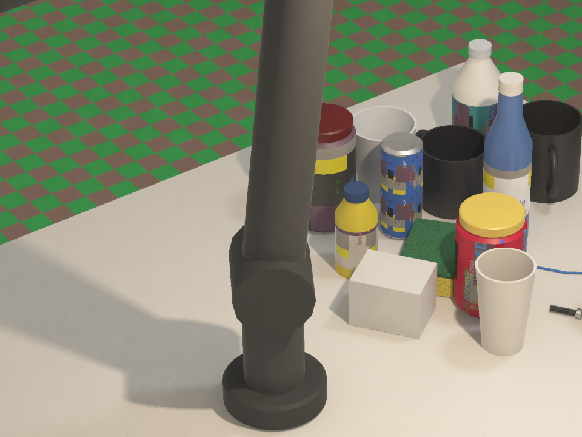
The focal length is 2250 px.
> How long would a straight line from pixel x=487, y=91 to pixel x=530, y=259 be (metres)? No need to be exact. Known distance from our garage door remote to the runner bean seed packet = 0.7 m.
0.4 m.
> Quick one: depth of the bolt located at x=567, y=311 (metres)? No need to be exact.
2.7 m.
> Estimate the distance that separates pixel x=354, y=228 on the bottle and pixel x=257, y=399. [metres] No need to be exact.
0.3 m.
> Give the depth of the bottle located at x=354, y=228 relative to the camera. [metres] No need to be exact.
2.8 m.
